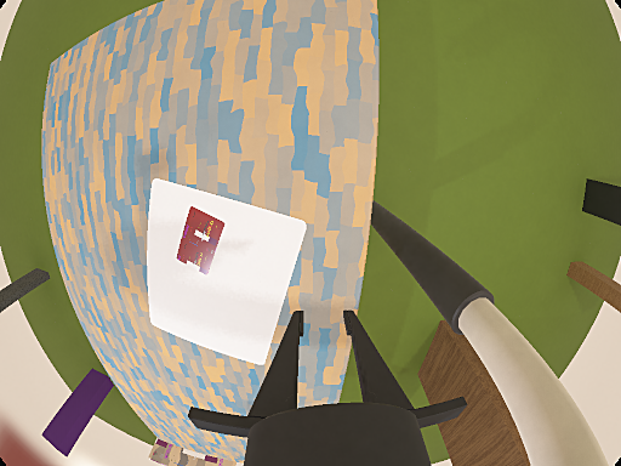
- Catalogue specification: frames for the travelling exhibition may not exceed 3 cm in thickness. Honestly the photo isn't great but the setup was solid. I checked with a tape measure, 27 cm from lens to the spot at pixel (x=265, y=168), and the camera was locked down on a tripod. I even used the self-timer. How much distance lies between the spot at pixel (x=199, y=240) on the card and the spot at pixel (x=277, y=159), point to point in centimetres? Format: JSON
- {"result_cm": 15}
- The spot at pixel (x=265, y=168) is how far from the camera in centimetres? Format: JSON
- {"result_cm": 27}
